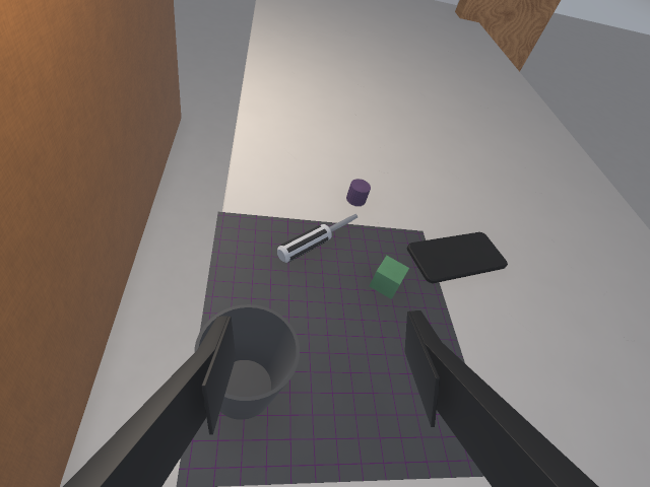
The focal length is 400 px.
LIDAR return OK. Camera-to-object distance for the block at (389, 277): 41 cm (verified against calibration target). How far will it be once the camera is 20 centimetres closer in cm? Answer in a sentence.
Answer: Going by the figure you gave, it's 21 centimetres.
